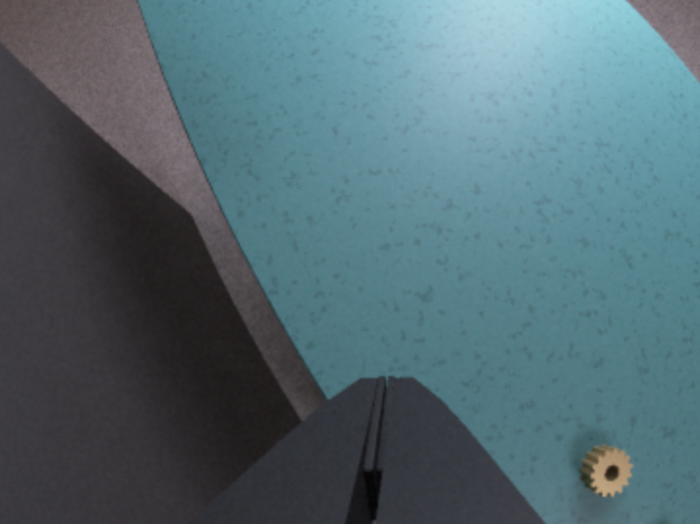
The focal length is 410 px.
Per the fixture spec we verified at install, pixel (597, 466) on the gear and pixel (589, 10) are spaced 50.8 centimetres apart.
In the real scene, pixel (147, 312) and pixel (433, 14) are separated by 51.6 centimetres, point to point.
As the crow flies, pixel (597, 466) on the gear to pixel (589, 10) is 50.8 centimetres.
